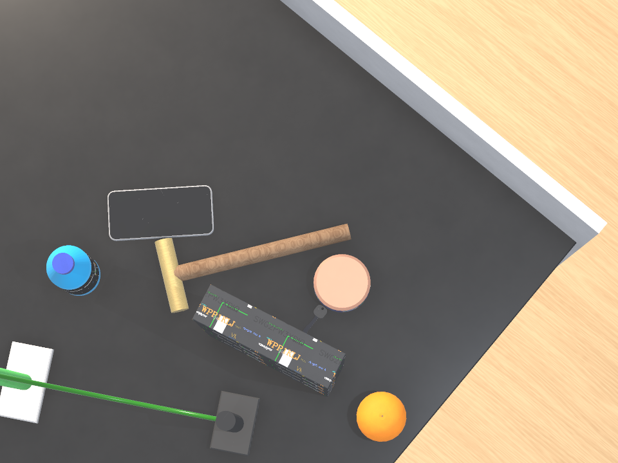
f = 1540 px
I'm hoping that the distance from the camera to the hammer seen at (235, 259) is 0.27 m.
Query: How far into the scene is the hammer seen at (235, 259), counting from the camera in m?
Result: Around 2.31 m
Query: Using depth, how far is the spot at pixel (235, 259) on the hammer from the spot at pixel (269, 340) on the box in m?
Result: Around 0.32 m
